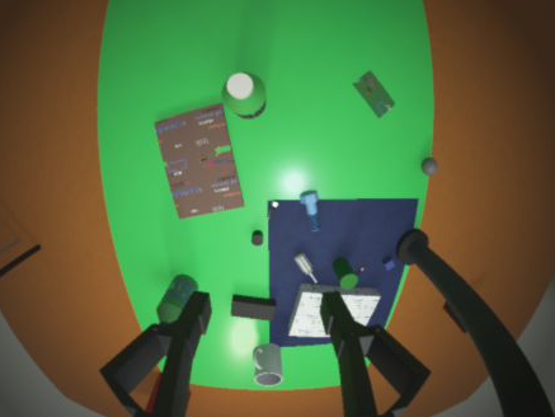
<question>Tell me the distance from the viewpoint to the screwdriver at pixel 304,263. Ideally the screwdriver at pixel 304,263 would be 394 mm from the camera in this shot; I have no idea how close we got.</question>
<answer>473 mm.</answer>
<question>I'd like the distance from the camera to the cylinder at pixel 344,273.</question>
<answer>435 mm.</answer>
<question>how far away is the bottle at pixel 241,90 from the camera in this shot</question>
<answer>243 mm.</answer>
